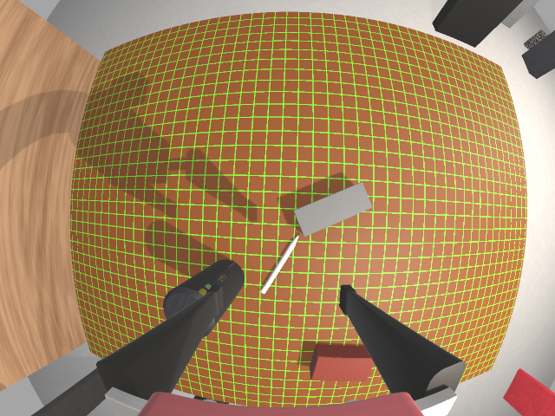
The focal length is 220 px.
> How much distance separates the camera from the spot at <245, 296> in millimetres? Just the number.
304
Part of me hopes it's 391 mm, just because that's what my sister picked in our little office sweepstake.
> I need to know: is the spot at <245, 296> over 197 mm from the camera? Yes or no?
yes
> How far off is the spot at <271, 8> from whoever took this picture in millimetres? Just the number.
1034
